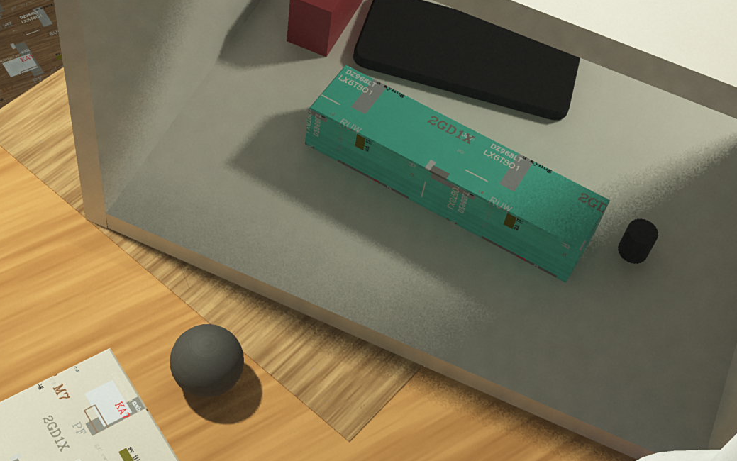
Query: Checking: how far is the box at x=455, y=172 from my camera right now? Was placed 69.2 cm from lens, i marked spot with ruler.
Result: 69.2 cm
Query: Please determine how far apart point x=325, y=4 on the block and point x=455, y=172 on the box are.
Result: ~14.8 cm
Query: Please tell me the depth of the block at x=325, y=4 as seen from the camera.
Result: ~75 cm
